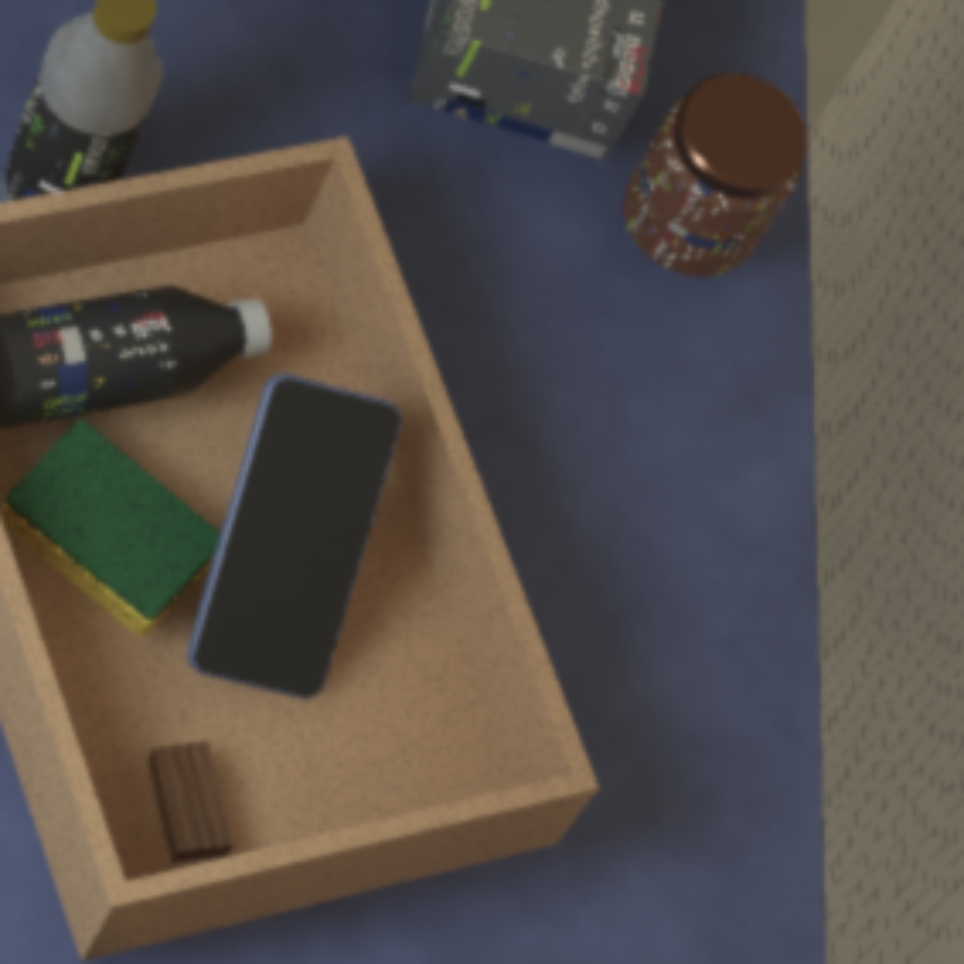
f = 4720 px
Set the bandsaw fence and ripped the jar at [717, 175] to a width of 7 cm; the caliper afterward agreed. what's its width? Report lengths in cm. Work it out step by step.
True size = 7.0 cm, as given
No estimate is needed, so the answer is 7.0 cm.
